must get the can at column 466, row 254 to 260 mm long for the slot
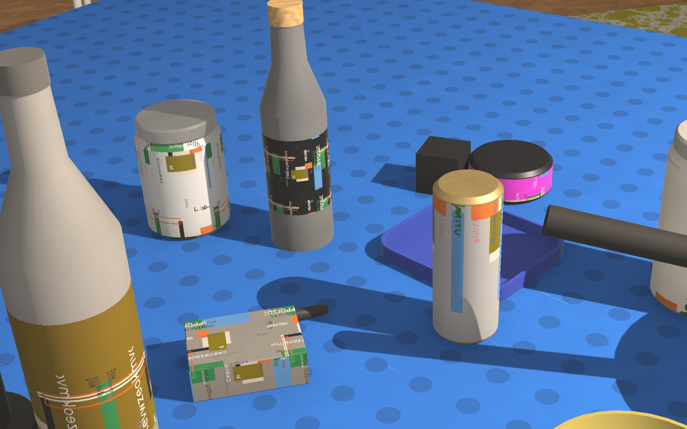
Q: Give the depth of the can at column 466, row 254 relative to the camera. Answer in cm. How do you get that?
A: Real span ≈ 13.9 cm
Edges: (468, 169), (468, 343)
Apparent span = 343 − 169 = 174 px
Focal length ≈ 960 px
Depth = focal length × real span / apparent span = 960 × 13.9 / 174 = 76.7 cm
